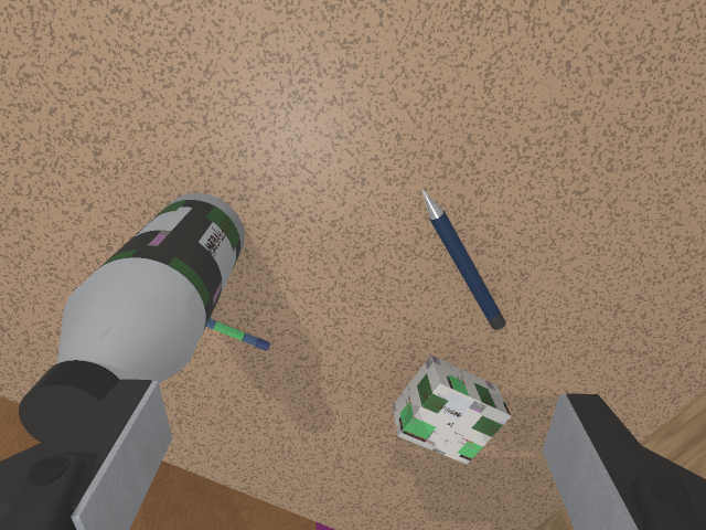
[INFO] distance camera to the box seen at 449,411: 33.9 centimetres.
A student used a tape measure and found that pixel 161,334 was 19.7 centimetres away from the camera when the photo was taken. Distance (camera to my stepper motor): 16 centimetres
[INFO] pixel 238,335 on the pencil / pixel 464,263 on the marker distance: 18.6 centimetres.
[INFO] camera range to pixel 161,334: 19.7 centimetres.
